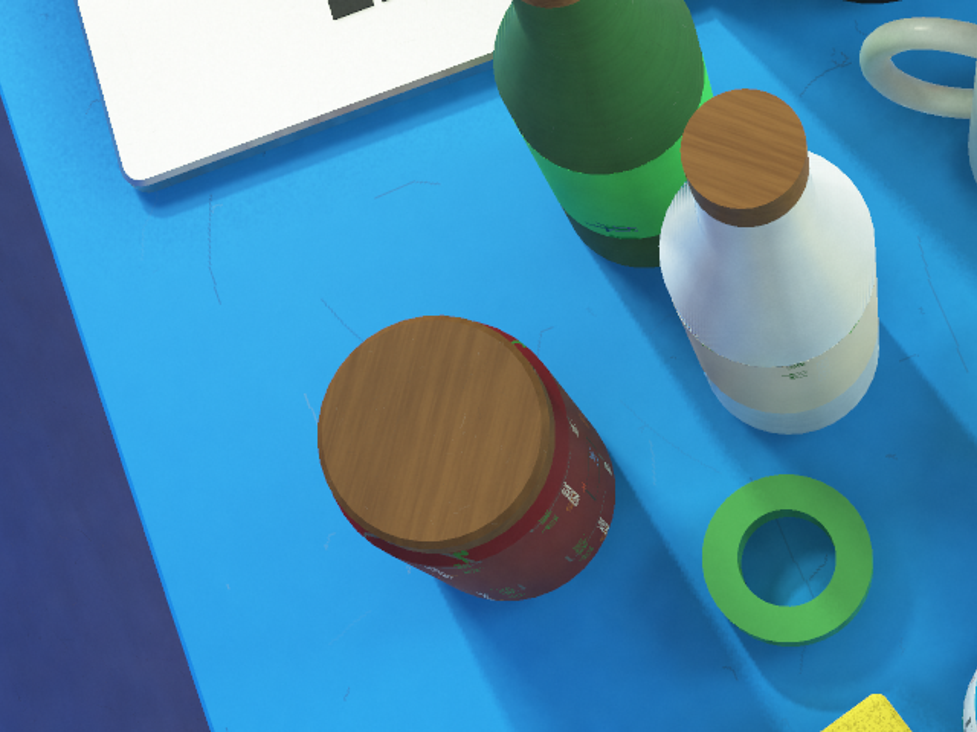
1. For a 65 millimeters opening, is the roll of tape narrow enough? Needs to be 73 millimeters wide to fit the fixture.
Yep
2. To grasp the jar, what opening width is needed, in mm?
73 millimeters
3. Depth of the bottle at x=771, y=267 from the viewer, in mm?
560 millimeters
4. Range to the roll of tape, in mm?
705 millimeters
